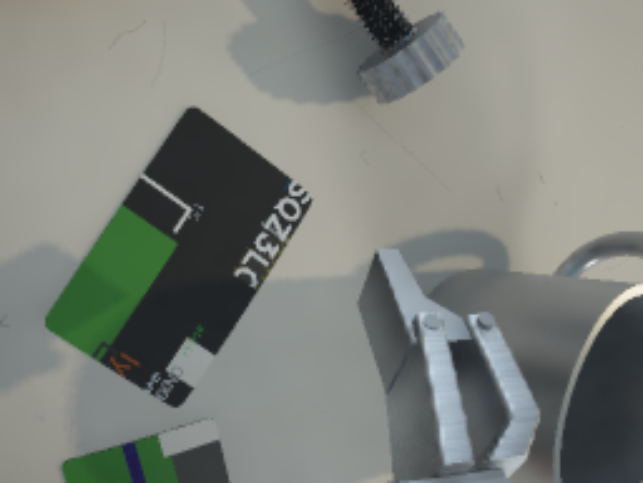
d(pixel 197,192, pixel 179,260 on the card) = 2.3 cm
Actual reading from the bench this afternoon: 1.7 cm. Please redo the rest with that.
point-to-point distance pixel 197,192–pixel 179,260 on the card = 1.7 cm
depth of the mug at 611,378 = 16.5 cm
